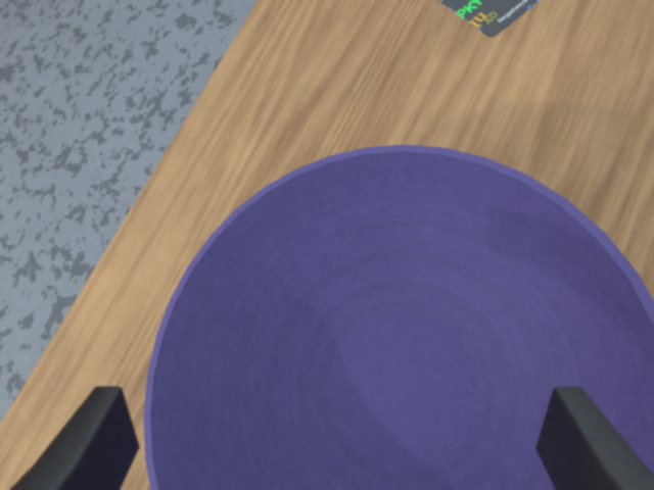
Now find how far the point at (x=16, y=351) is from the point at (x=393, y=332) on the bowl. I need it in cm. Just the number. 24.7
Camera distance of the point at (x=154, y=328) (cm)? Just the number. 25.7
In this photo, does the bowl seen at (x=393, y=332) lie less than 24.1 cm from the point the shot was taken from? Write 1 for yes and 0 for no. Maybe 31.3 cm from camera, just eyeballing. 1
